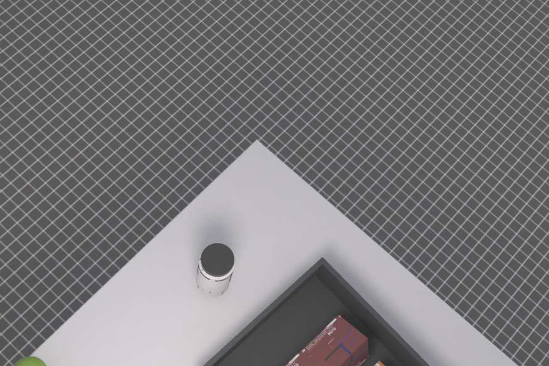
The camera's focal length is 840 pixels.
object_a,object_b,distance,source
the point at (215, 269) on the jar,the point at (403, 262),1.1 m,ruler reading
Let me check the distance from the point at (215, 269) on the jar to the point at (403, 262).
From what you told me, 1.1 m.
